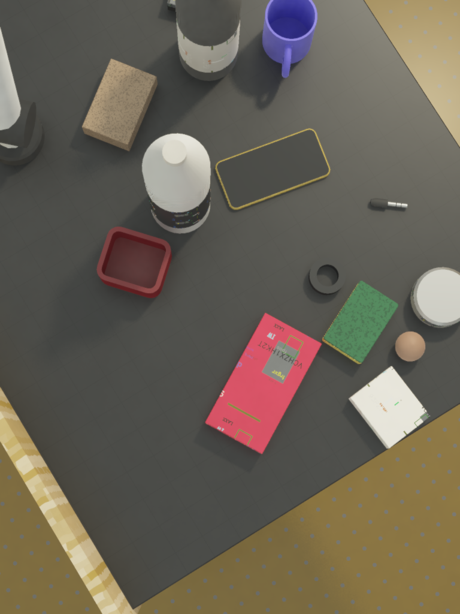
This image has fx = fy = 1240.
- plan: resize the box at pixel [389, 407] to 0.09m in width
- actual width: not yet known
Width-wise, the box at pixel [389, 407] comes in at 0.08m.
